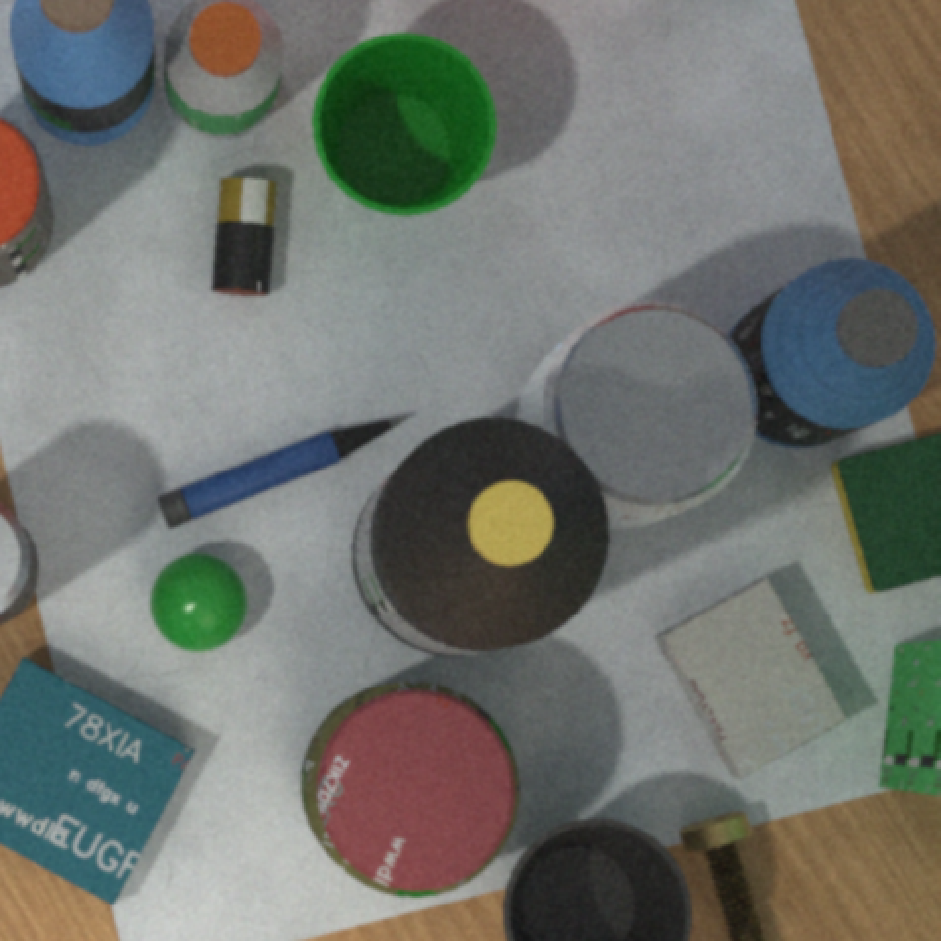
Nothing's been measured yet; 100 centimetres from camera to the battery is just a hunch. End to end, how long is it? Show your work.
Depth ~ 175.2 cm
Endpoints: (240, 295), (249, 177)
Apparent size = sqrt((249 - 240)**2 + (295 - 177)**2) = 118 px
Focal length ~ 3990 px
Actual size = depth * apparent size / focal length = 175.2 * 118 / 3990 = 5.2 cm
